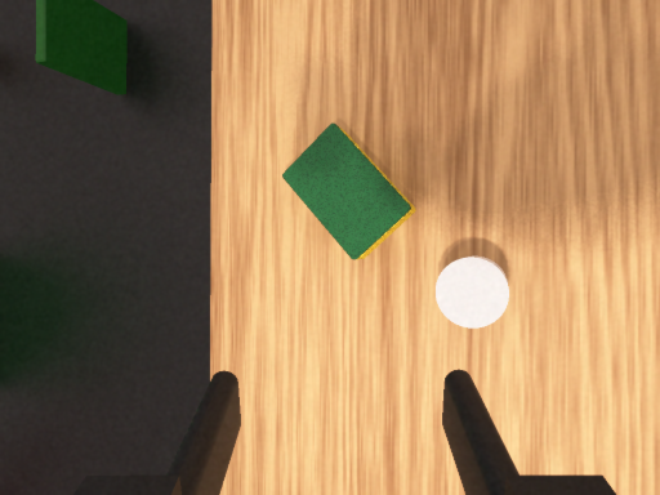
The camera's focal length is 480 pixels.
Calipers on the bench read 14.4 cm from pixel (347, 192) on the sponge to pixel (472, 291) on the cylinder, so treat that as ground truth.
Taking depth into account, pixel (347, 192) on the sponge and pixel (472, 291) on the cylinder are 14.4 cm apart.
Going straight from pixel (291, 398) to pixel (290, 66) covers 34.5 cm.
